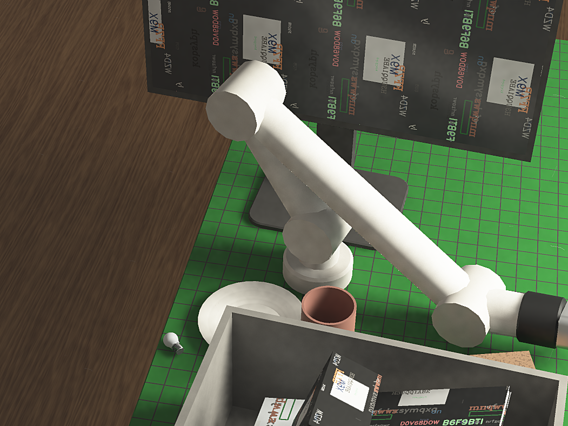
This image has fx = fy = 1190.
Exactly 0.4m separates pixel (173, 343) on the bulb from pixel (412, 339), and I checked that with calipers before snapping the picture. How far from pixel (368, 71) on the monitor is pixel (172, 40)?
0.35m.
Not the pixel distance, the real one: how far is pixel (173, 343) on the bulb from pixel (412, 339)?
0.4m.
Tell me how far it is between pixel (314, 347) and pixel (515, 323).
0.36m.
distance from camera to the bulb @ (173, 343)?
1.95m.
